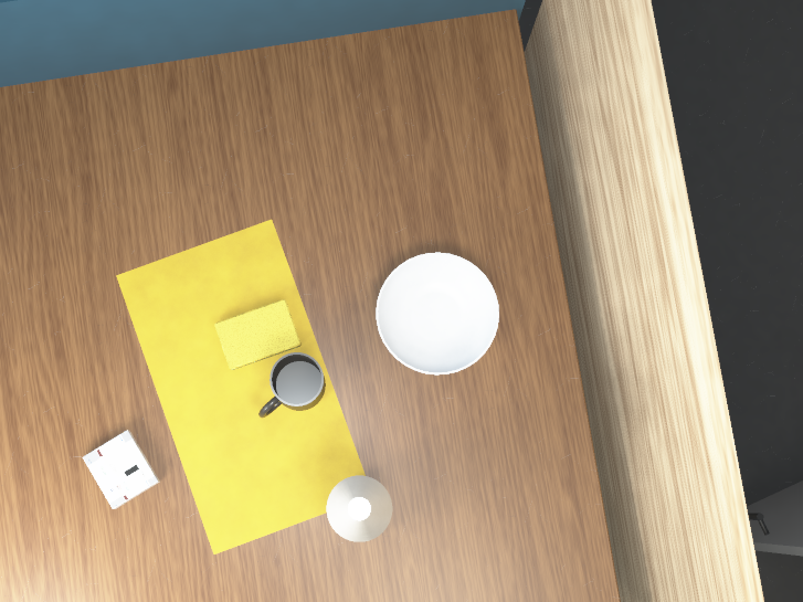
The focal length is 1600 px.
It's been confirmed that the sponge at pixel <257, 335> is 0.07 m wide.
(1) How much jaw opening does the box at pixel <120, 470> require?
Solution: 0.08 m wide.
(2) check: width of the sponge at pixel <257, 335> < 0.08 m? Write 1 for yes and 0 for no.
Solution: 1
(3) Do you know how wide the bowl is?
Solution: 0.18 m
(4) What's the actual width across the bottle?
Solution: 0.08 m
